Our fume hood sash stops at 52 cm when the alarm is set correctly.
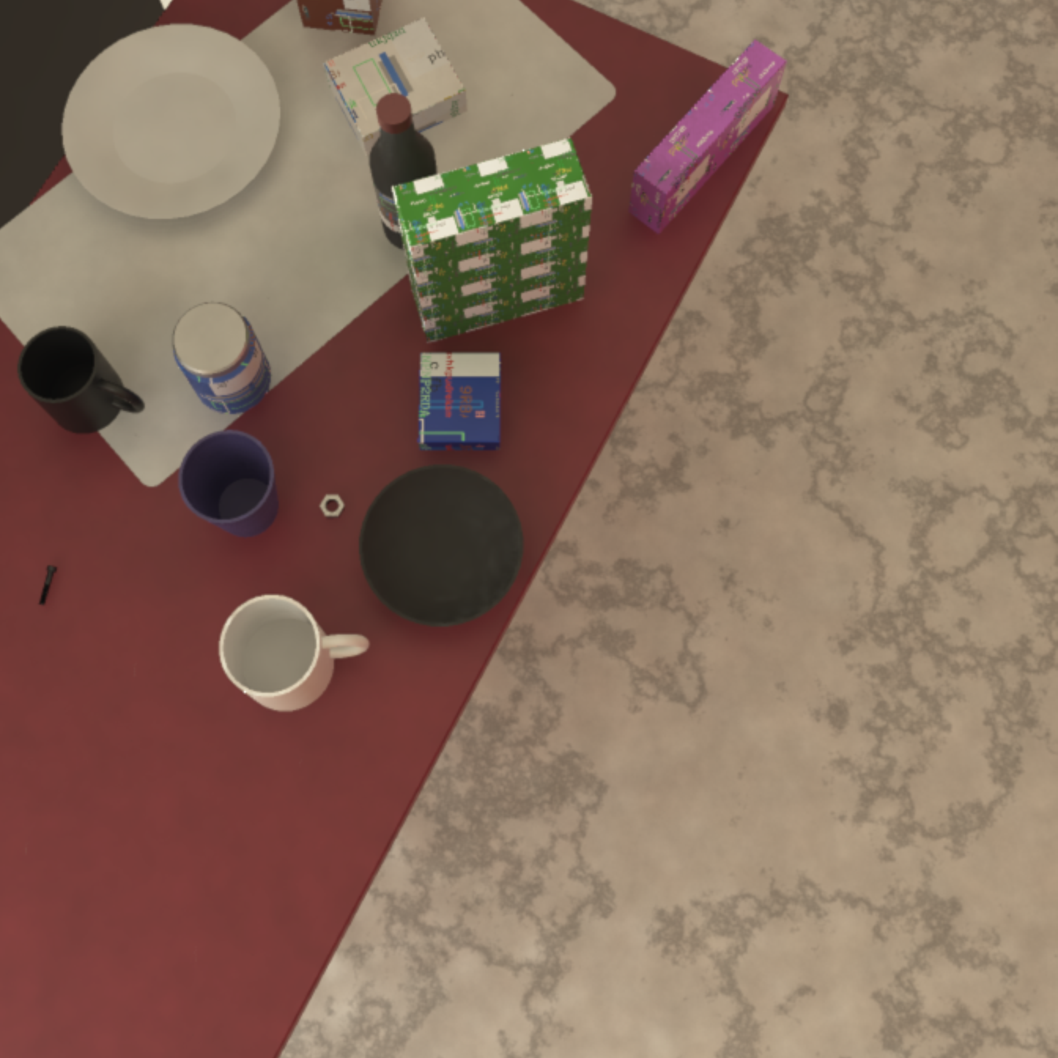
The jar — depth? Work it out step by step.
Real size ≈ 7.1 cm
Endpoints: (185, 376), (257, 340)
Size in the image = √((257 - 185)² + (376 - 340)²) = 80 px
Focal length ≈ 1530 px
Distance from the camera = focal length × real size / size in the image = 1530 × 7.1 / 80 = 135.8 cm
